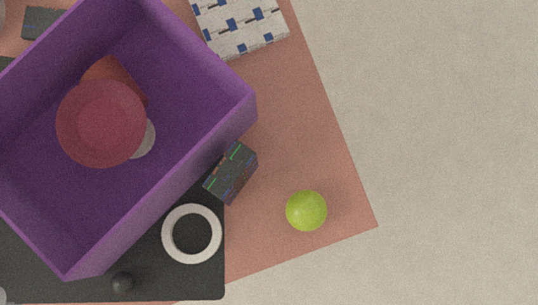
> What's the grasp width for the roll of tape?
Looks like 106 millimetres.
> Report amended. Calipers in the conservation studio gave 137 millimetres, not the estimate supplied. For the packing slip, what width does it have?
137 millimetres
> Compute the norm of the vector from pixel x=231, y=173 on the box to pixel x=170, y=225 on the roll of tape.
Straight line: 270 millimetres.
